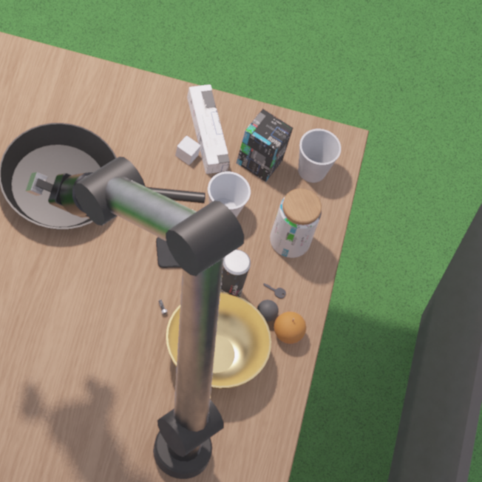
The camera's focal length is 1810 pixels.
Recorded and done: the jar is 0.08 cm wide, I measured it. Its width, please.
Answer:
Roughly 0.08 m. The 0.08 cm figure must have the wrong number or unit.
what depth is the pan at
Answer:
3.59 m
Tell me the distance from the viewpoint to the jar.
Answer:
3.42 m
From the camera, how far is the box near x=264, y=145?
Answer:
3.52 m
